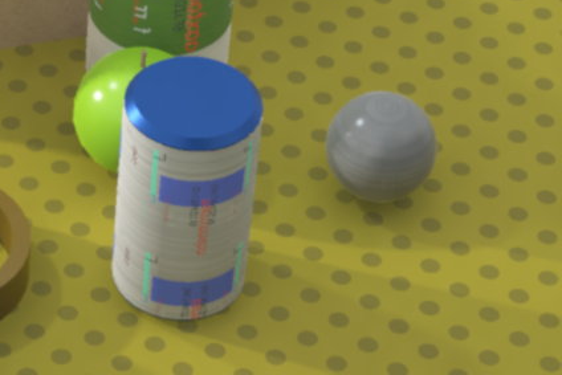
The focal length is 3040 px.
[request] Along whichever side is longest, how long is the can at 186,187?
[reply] 0.13 m
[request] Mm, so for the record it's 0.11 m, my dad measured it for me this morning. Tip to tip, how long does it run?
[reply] 0.11 m
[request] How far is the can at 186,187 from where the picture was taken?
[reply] 1.19 m
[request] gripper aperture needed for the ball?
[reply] 0.05 m
